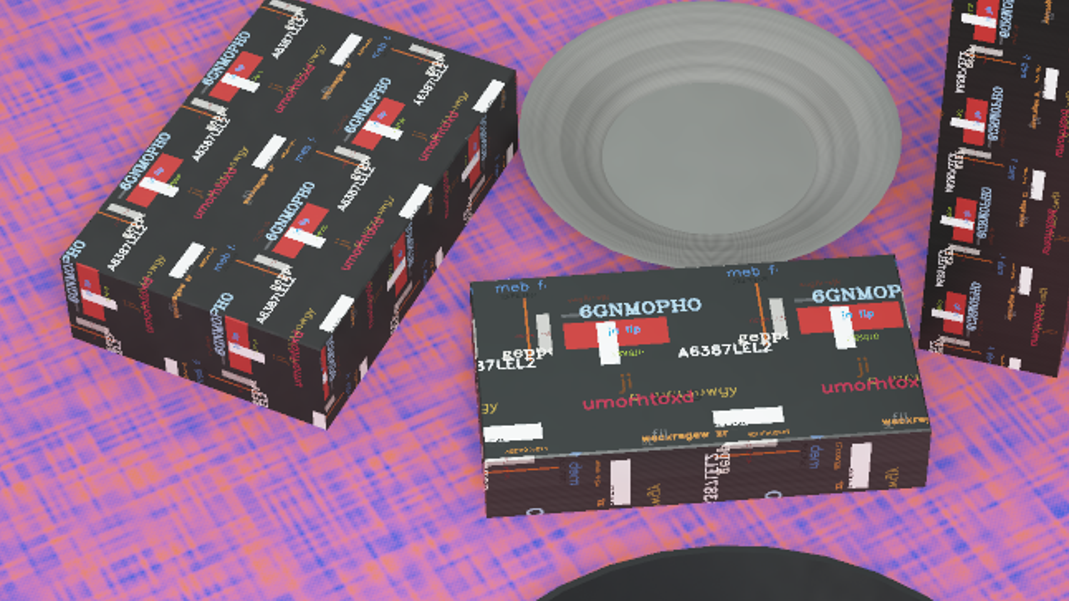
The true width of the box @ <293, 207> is 0.13 meters.
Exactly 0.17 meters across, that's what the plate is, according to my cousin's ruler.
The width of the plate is 0.17 meters.
